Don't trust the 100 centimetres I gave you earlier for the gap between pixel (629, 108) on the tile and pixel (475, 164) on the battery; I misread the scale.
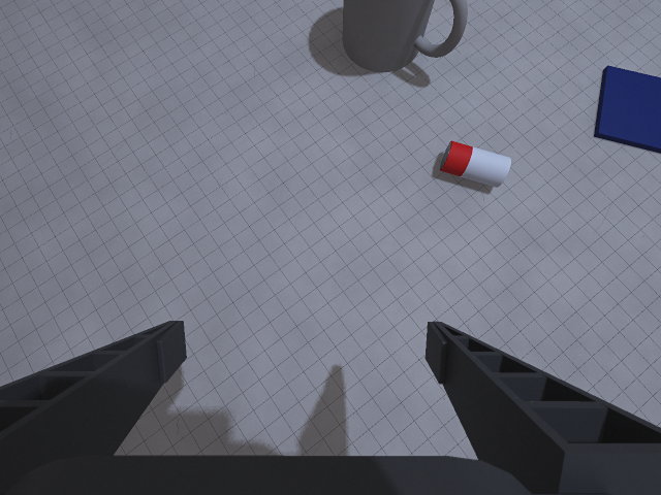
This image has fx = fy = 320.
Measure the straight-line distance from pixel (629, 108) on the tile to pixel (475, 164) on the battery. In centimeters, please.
16.7 centimetres

